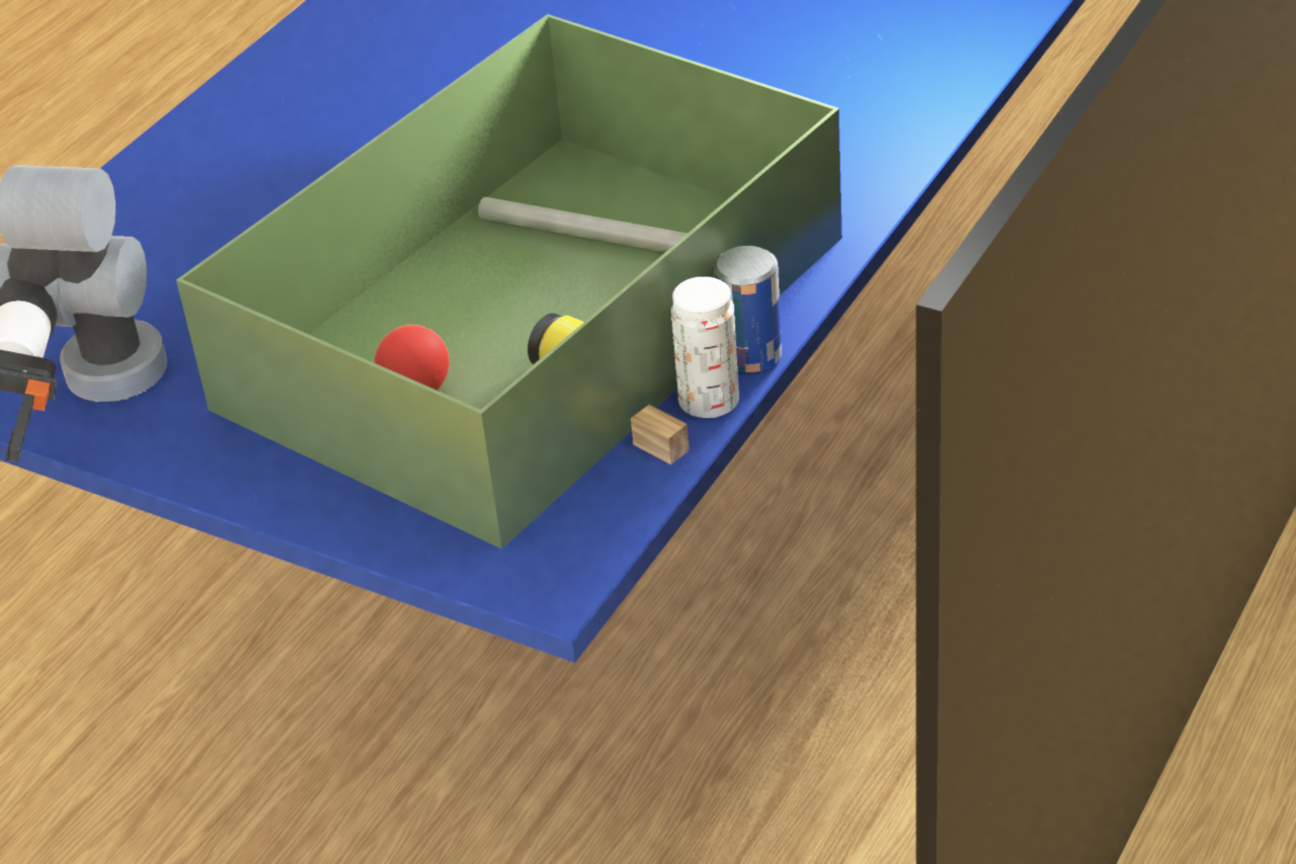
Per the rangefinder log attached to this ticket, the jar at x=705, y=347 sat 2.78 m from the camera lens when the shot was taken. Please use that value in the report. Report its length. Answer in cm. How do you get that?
Distance from the camera = 278.0 cm, as given
Edge pixels: (700, 277), (709, 418)
Size in pixels = sqrt((709 - 700)^2 + (418 - 277)^2) = 141 px
Focal length ≈ 2360 px
True size = distance from the camera * size in pixels / focal length = 278.0 * 141 / 2360 = 16.6 cm
